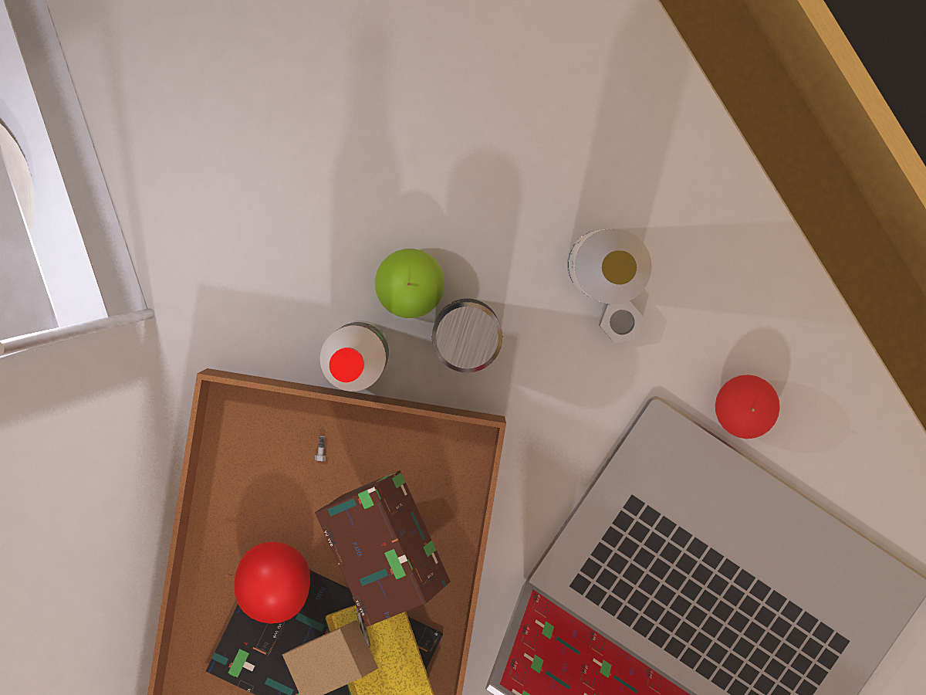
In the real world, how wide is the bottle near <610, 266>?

0.07 metres

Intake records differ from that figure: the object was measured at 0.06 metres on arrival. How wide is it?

0.06 metres

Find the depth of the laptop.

1.7 metres

